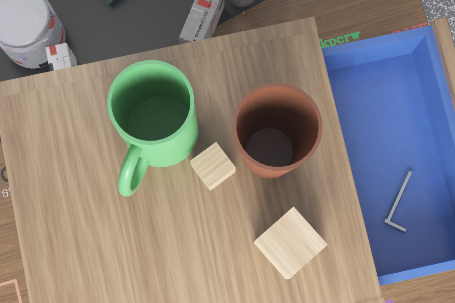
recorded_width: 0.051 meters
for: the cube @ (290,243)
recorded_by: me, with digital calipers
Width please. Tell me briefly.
The stated value is 0.051 meters.
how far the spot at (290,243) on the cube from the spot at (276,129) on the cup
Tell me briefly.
It comes to 0.126 meters.
